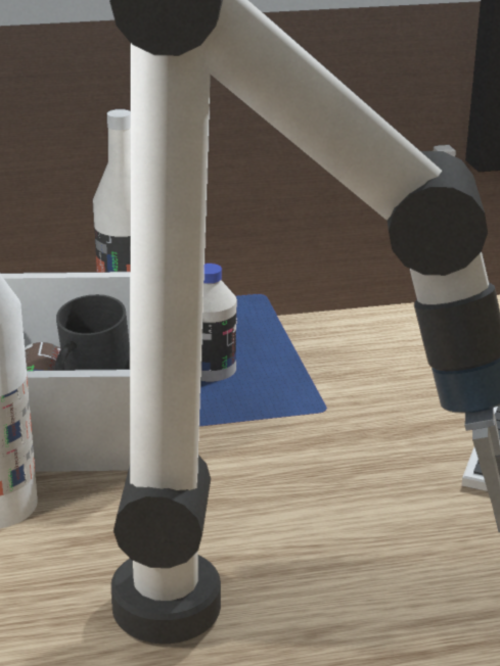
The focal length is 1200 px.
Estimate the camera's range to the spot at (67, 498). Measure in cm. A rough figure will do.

around 127 cm

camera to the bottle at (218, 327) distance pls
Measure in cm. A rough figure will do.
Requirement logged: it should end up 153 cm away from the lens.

around 146 cm

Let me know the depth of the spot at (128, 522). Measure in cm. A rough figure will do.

around 103 cm

